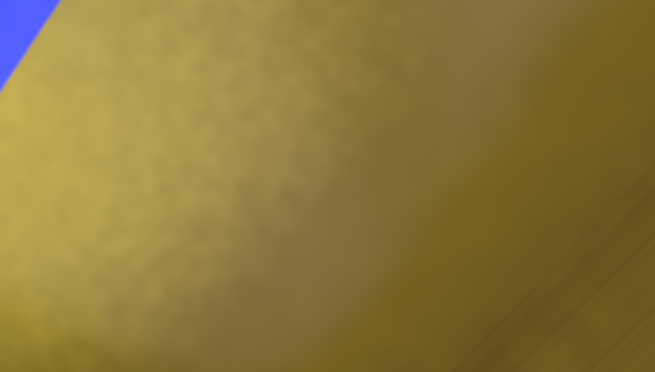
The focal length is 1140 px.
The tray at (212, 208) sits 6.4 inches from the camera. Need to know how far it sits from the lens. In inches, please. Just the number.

6.4

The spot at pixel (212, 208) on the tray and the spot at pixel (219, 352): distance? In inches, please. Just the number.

1.1

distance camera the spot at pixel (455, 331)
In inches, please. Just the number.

7.1

